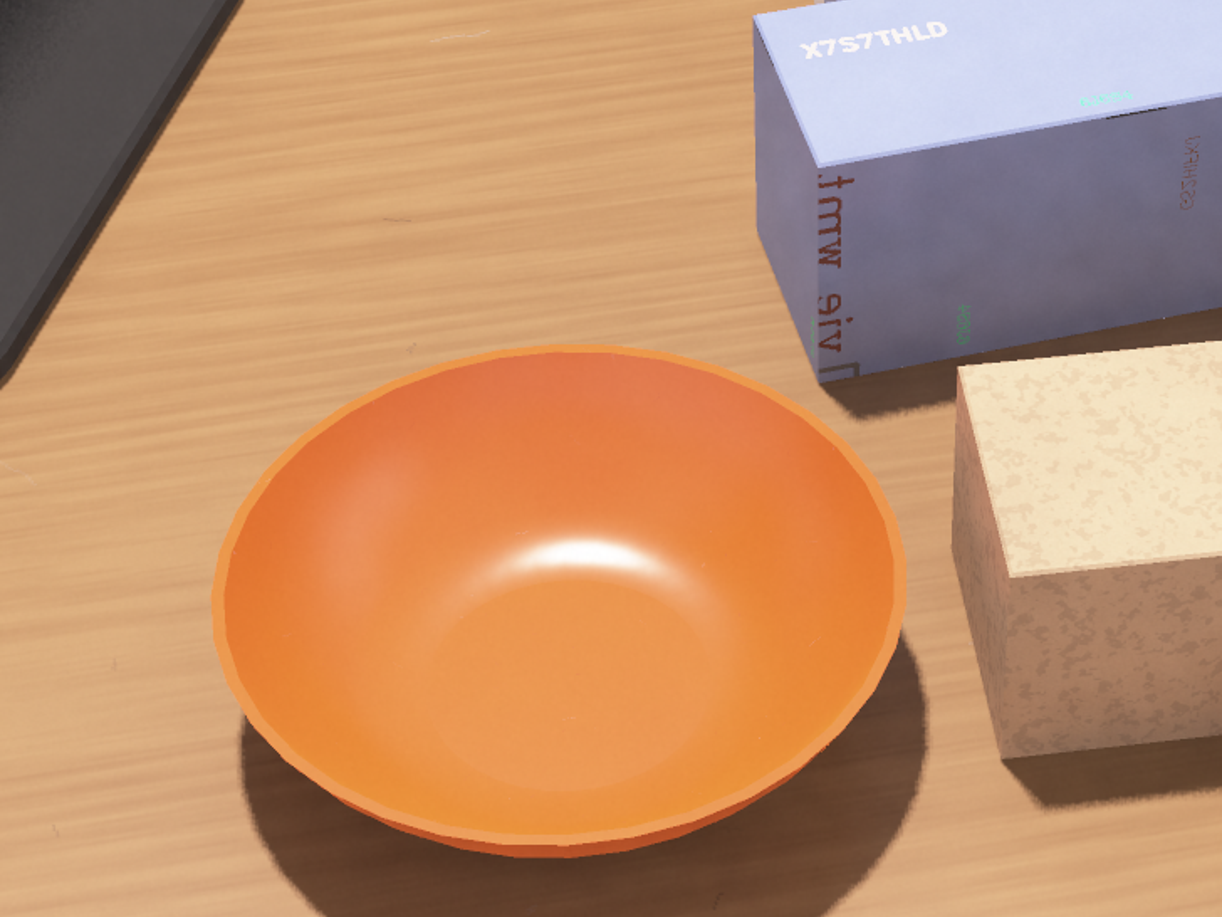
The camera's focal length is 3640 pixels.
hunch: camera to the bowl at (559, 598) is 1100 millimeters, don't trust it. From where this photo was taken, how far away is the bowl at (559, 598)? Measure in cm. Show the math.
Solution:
Physical size: about 16.3 cm
Opposite edges: (212, 601), (905, 601)
Size in the image = 905 - 212 = 693 px
Distance = focal length * physical size / size in the image = 3640 * 16.3 / 693 = 85.6 cm
